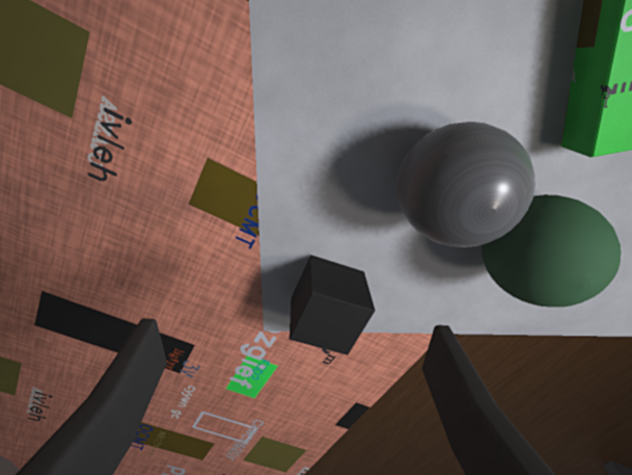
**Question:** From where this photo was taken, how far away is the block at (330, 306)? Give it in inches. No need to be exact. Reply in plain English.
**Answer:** 8in or so.

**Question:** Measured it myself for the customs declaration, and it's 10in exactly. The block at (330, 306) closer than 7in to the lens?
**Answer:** no

